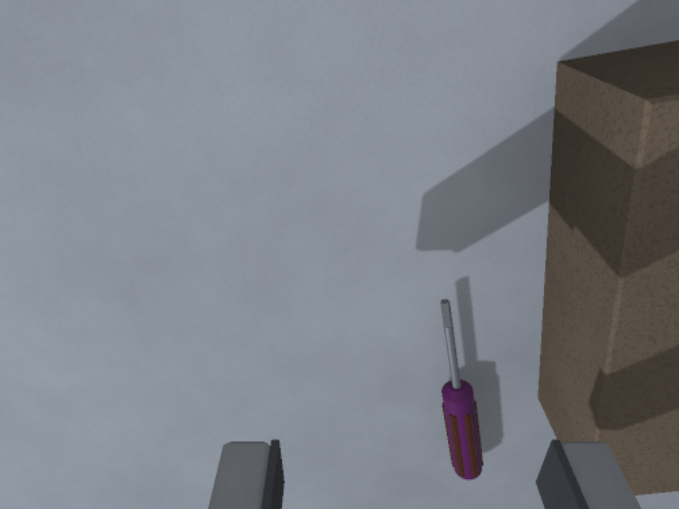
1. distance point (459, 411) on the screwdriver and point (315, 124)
Looks like 4.5 in.
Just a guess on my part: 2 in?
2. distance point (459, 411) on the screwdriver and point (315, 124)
Estimated: 4.5 in.
